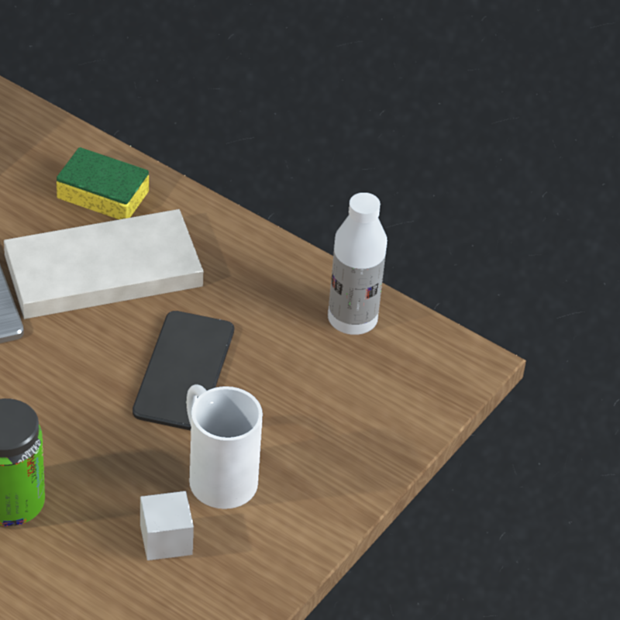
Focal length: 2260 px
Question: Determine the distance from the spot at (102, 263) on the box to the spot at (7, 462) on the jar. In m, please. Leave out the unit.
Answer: 0.35

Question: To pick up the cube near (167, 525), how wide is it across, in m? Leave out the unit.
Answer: 0.05

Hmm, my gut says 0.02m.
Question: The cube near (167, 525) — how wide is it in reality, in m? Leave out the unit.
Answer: 0.05

